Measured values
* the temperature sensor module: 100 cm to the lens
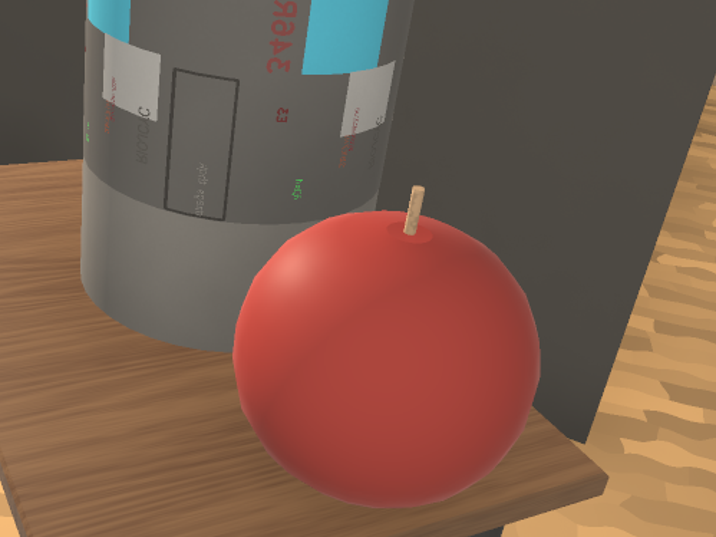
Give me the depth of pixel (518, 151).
Roughly 38.3 cm.

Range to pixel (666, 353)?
Somewhere near 50.4 cm.

